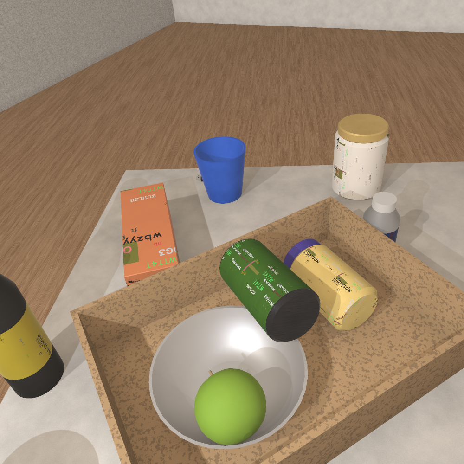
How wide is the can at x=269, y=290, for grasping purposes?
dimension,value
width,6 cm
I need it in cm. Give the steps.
Actual size = 6.0 cm (from the question)
Answer: 6.0 cm
